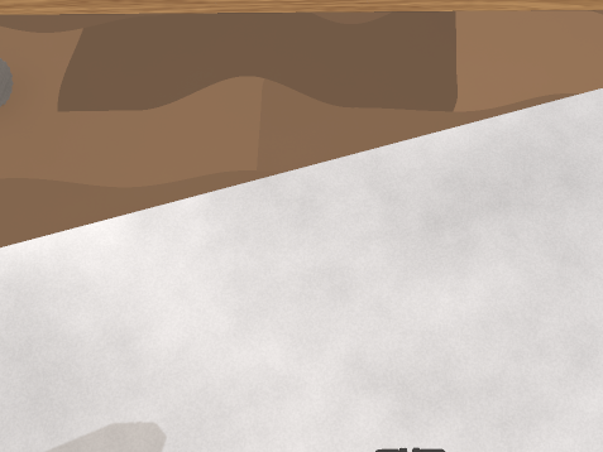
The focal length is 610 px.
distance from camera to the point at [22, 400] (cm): 20.9
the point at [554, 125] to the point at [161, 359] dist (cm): 17.2
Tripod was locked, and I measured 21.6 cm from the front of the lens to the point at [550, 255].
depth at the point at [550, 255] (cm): 21.6
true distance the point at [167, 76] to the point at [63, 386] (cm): 12.6
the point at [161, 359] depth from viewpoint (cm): 21.2
